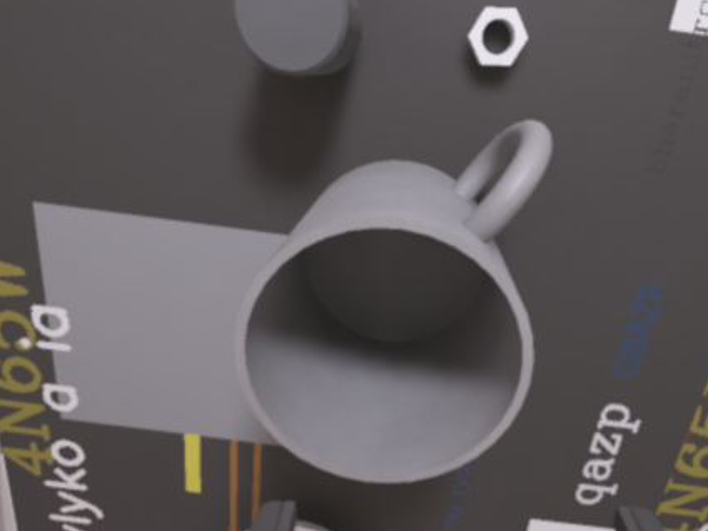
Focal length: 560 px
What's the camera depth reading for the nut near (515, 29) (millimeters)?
about 217mm
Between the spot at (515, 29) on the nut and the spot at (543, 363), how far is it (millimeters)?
about 150mm
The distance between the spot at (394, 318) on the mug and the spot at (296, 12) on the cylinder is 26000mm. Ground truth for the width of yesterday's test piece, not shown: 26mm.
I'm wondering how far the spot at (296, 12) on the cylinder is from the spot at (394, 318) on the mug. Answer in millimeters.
It looks closer to 137mm, so I'd double-check that 26000mm.
